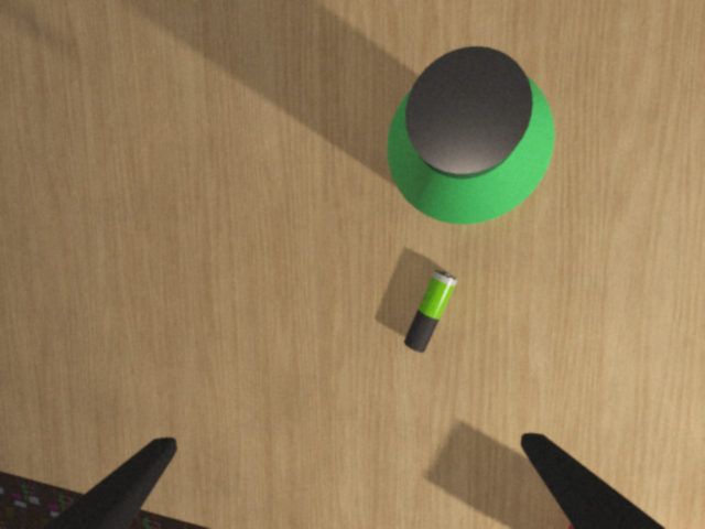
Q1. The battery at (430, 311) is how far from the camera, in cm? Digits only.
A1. 22.2

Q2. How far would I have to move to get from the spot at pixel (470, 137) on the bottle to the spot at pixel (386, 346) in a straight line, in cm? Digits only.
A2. 17.8

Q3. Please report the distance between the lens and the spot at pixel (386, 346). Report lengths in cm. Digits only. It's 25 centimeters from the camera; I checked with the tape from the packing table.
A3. 25

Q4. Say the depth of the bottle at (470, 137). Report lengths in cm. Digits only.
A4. 9.3

